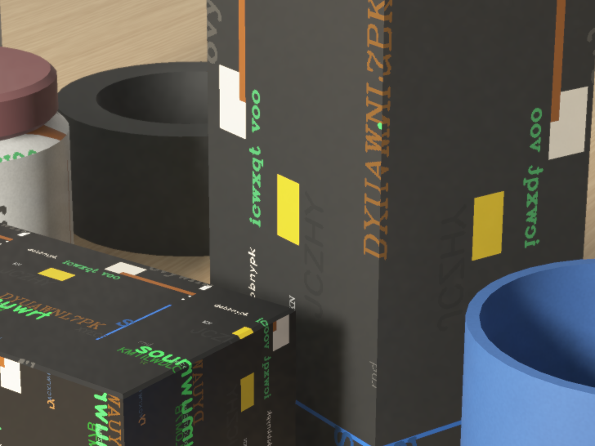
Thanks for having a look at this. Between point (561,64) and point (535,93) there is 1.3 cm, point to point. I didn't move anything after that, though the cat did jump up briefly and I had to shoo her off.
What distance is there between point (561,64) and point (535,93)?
1.3 cm

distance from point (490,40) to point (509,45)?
~0.8 cm

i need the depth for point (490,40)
~55.4 cm

